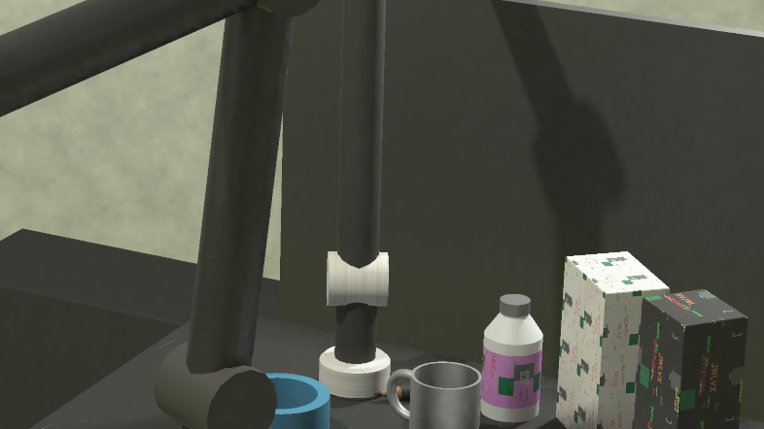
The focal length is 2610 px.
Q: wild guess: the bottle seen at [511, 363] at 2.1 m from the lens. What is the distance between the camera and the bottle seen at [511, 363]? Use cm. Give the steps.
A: Real size ≈ 12.9 cm
Opposite edges: (508, 422), (515, 294)
Size in the image = √((515 − 508)² + (422 − 294)²) = 128 px
Distance from the camera = focal length × real size / size in the image = 2610 × 12.9 / 128 = 263.0 cm
